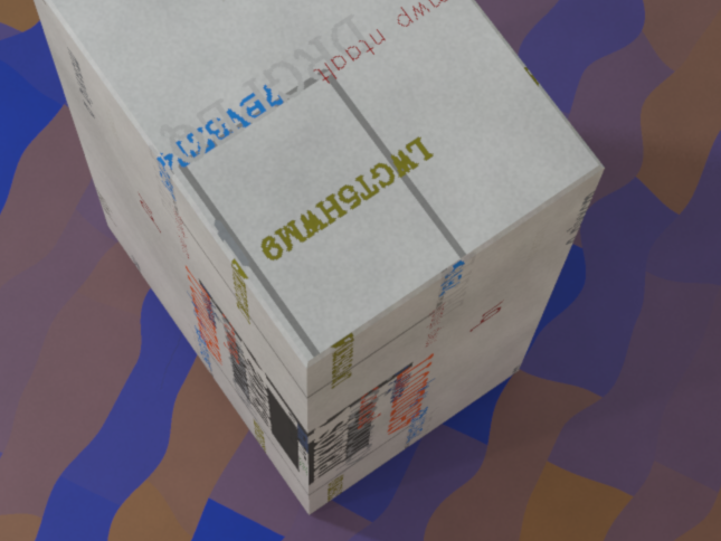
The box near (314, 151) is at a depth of 13.8 in.
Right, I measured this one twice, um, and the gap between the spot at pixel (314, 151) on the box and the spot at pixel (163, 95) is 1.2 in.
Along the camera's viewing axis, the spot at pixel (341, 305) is 14.4 in out.
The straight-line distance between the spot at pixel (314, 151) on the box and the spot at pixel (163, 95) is 1.2 in.
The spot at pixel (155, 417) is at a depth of 20.8 in.
